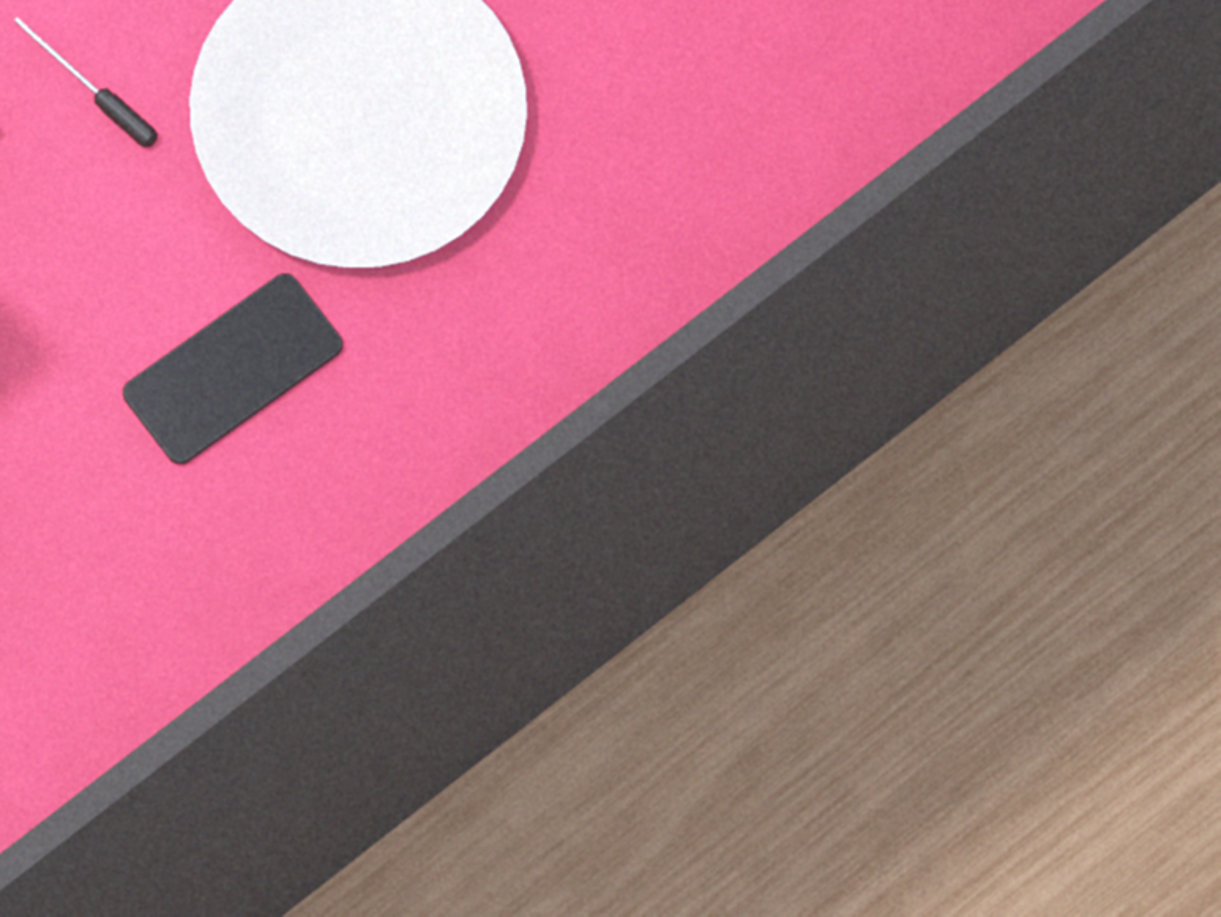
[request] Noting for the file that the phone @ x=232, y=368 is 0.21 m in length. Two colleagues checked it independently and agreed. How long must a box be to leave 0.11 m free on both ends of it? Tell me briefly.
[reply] That comes to 0.43 m.
